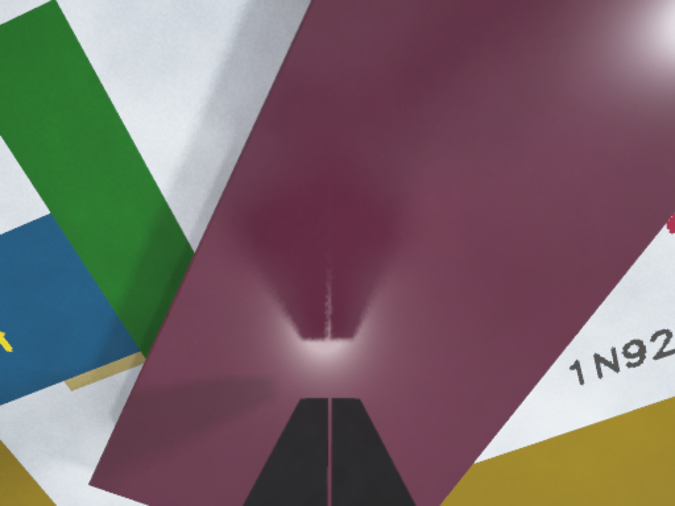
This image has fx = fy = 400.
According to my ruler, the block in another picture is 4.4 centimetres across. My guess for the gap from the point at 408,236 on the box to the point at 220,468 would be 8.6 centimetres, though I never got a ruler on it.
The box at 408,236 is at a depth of 10.8 centimetres.
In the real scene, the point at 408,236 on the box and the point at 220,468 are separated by 9.6 centimetres, point to point.
